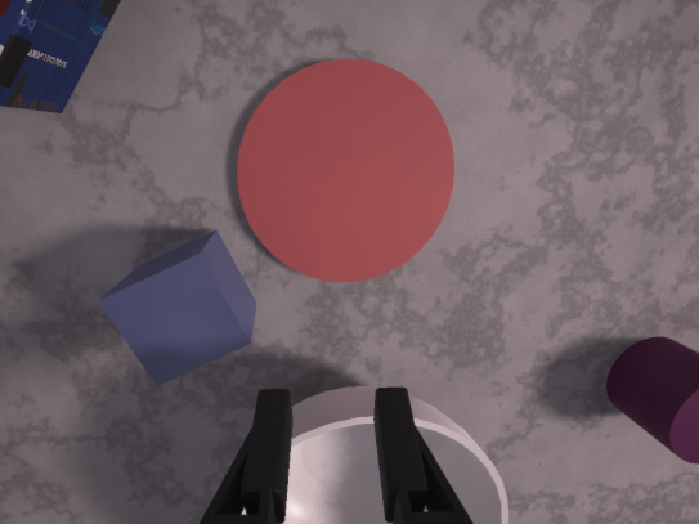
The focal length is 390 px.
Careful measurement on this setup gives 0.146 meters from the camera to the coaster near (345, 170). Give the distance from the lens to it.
0.146 meters from the camera.
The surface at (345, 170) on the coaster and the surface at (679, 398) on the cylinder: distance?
It comes to 0.163 meters.
